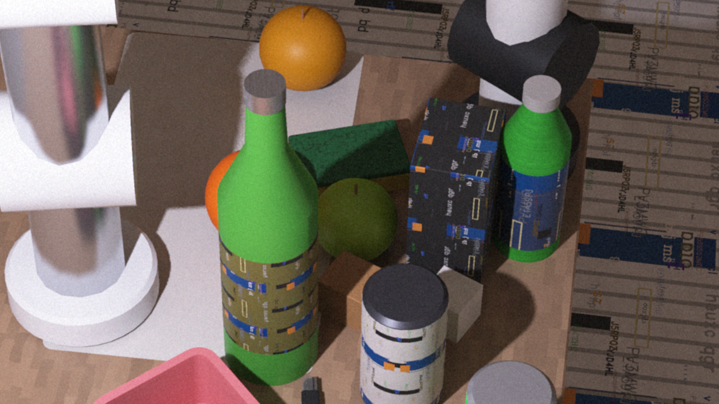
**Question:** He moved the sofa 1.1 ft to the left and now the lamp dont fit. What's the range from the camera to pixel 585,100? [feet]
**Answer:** 6.4 ft

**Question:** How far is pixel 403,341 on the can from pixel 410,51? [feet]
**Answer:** 4.9 ft

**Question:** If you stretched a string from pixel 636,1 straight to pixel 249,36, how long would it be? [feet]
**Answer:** 1.9 ft

